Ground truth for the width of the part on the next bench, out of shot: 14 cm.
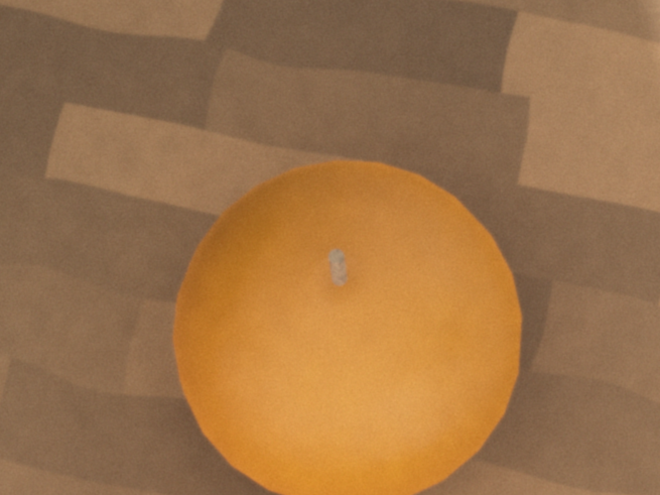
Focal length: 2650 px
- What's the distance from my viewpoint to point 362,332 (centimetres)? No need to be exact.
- 43 cm.
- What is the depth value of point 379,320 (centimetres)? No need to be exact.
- 43 cm.
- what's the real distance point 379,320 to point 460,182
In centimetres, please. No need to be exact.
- 7 cm.
